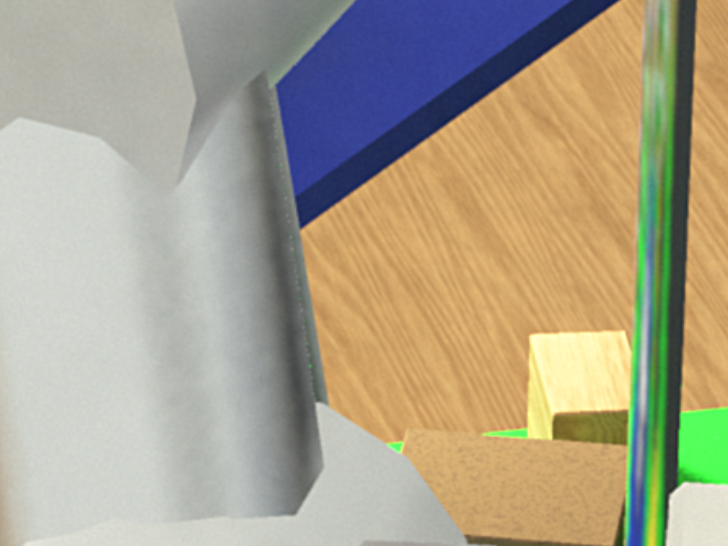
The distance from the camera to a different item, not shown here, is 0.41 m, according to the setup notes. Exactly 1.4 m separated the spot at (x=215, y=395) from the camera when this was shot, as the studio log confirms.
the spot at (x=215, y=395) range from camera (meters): 1.4
